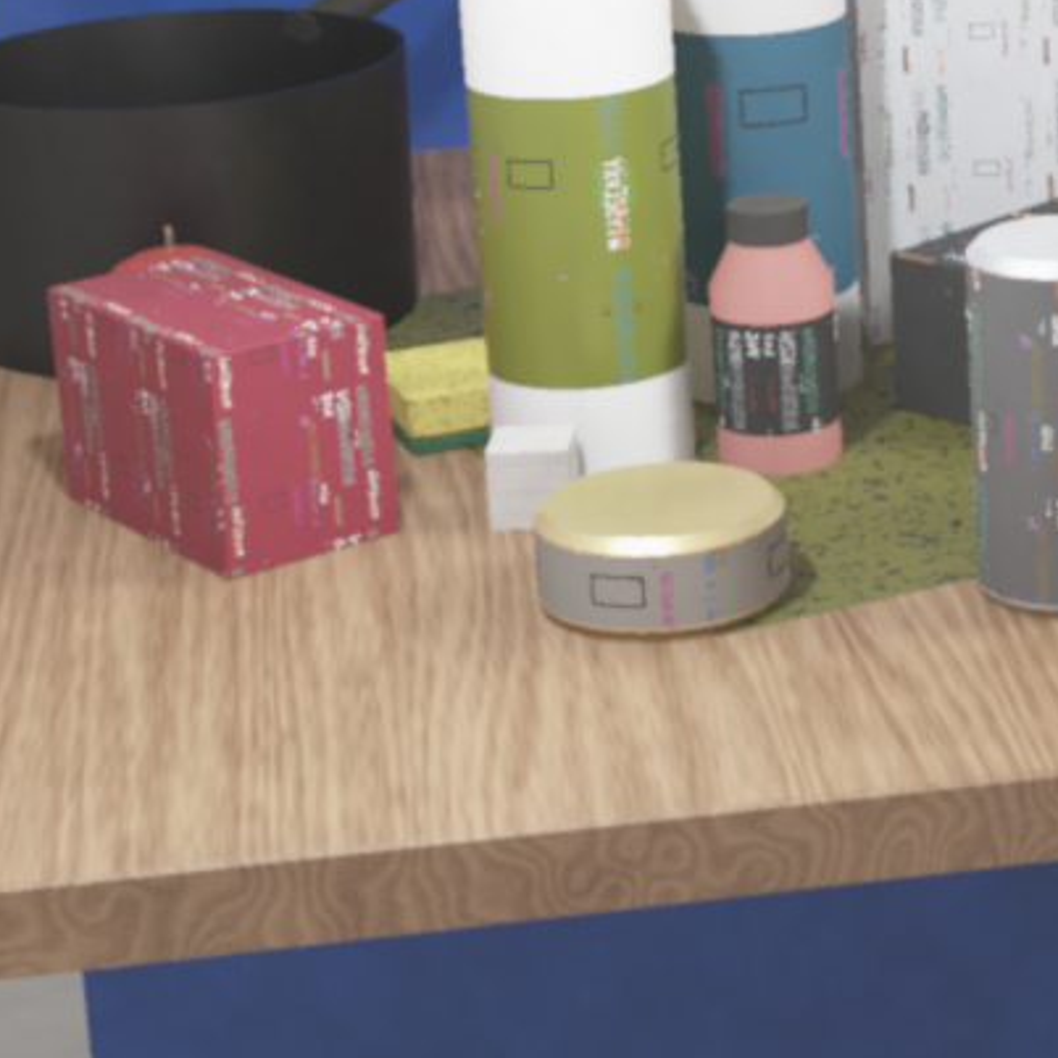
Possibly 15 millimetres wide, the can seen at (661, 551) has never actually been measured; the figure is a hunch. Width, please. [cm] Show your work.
Distance ≈ 121.6 cm
Endpoints: (535, 559), (784, 542)
Apparent size = sqrt((784 - 535)^2 + (559 - 542)^2) = 250 px
Focal length ≈ 3670 px
Real size = distance * apparent size / focal length = 121.6 * 250 / 3670 = 8.3 cm
